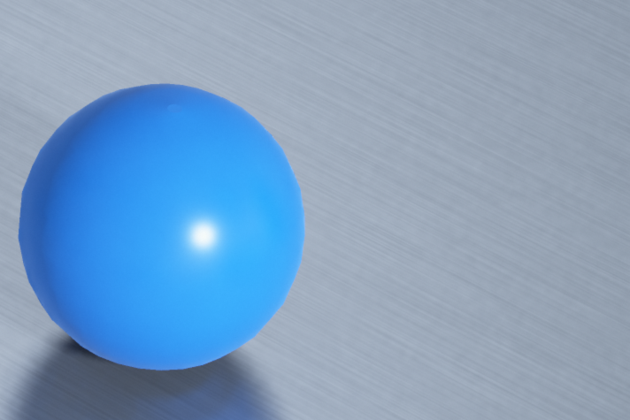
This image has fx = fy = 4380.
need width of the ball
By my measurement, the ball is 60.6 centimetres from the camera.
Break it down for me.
Distance from the camera = 60.6 cm (from the question)
Edges: (54, 131), (267, 320)
Span in pixels = √((267 − 54)² + (320 − 131)²) = 285 px
Real span = distance from the camera × span in pixels / focal length = 60.6 × 285 / 4380 = 3.9 cm
